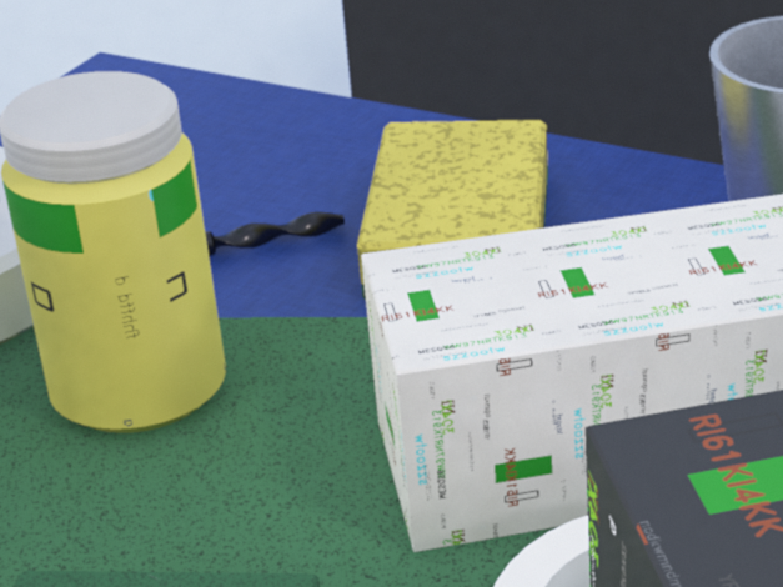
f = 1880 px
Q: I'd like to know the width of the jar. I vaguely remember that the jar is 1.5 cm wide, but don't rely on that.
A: approximately 6.1 cm
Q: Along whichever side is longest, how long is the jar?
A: approximately 12.5 cm
